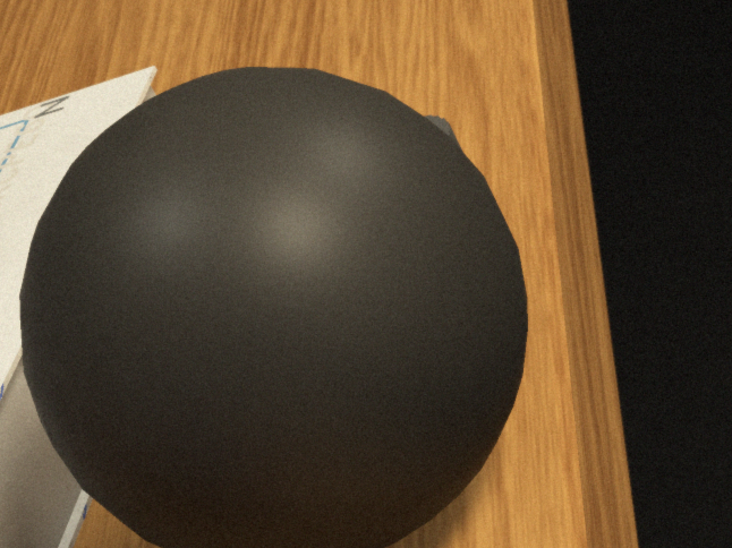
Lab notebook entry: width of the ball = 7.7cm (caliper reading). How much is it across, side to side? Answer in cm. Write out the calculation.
Actual size ≈ 7.7 cm (your figure)
No estimate is needed, so the answer is 7.7 cm.
